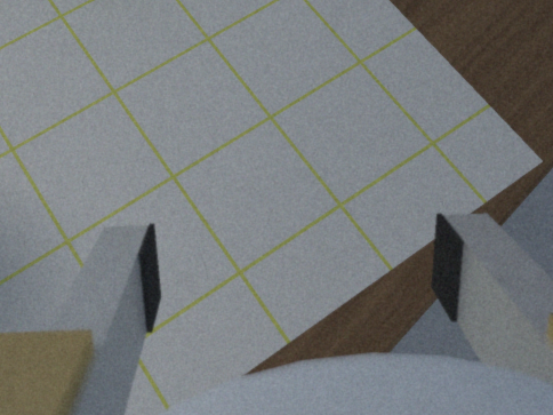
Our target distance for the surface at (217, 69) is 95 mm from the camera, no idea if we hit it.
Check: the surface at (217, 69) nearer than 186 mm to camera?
No
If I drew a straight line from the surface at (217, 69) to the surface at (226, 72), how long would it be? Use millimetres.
Roughly 4 mm
